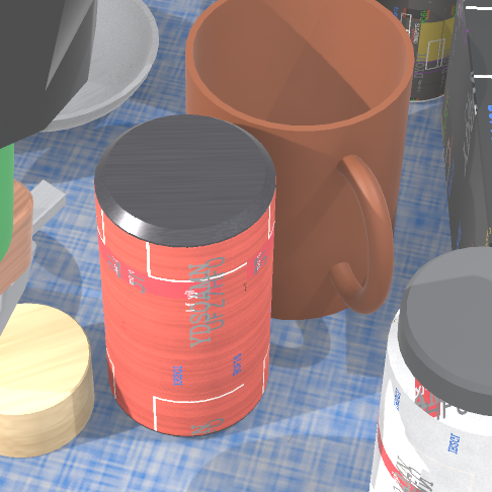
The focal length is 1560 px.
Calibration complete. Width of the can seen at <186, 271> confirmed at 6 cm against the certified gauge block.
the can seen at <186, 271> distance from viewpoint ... 53 cm
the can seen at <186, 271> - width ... 6 cm
